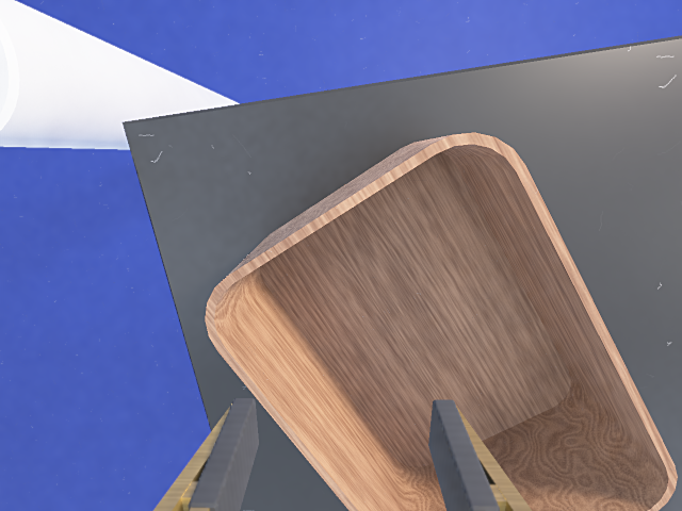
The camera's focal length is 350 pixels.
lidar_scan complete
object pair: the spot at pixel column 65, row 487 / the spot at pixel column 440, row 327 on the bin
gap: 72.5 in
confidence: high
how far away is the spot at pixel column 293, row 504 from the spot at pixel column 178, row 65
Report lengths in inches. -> 42.1 in
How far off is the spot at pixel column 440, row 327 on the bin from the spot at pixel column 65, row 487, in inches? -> 72.5 in
